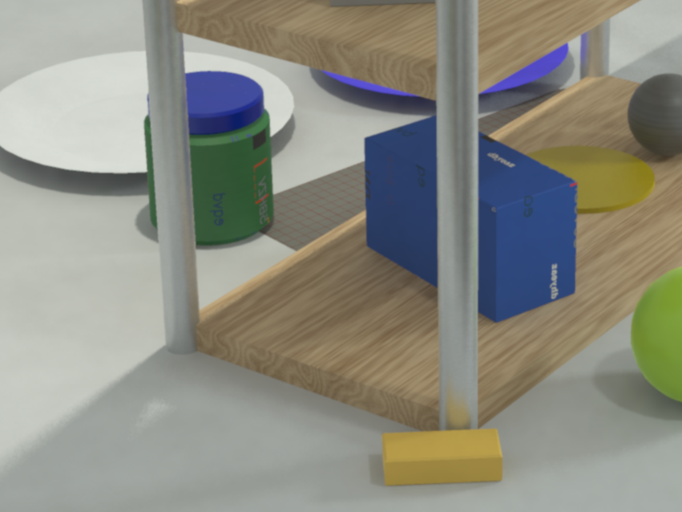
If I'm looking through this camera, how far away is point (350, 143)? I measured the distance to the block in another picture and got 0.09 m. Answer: 1.72 m
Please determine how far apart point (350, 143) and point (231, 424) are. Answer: 0.4 m
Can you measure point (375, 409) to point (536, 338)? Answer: 0.11 m
